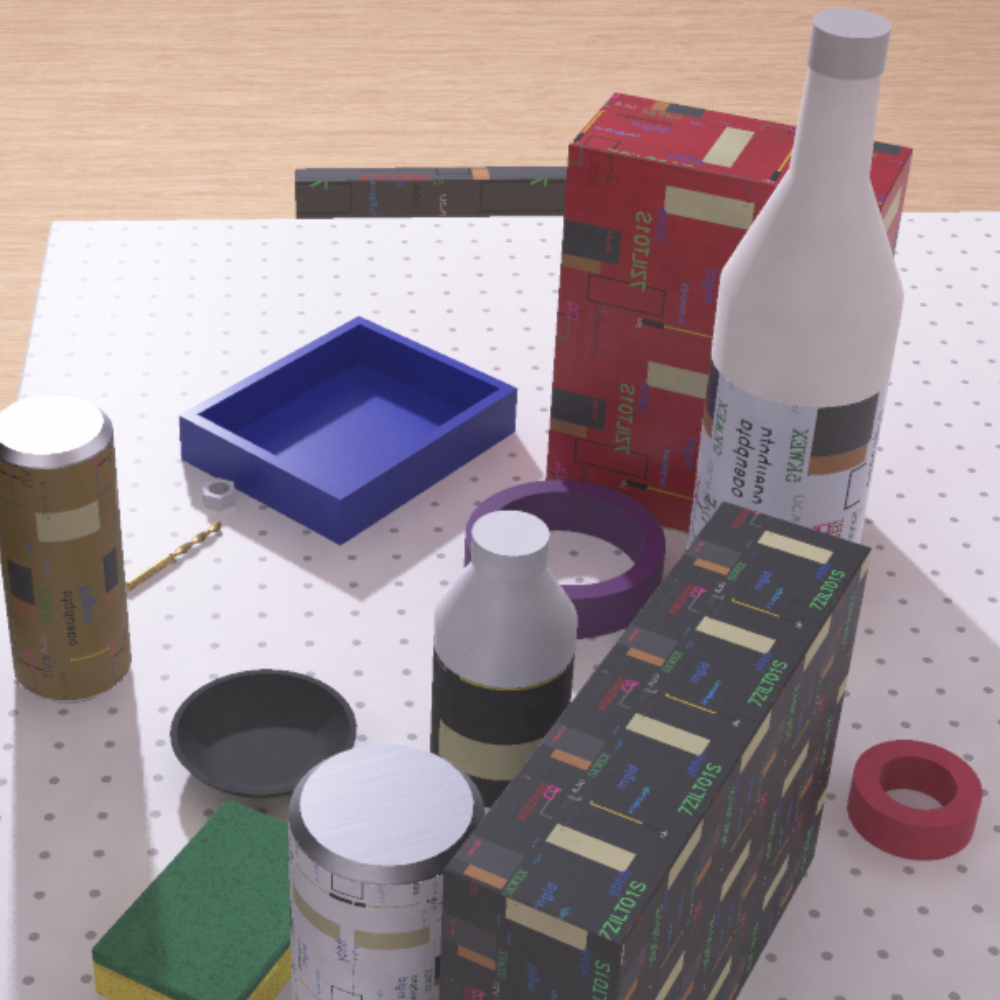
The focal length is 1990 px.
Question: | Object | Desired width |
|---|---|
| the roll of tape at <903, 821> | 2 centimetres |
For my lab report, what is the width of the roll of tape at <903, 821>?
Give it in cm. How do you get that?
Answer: Depth: about 81.8 cm
Edge pixels: (850, 787), (978, 812)
Span in the image = sqrt((978 - 850)^2 + (812 - 787)^2) = 130 px
Physical span = depth * span in the image / focal length = 81.8 * 130 / 1990 = 5.3 cm
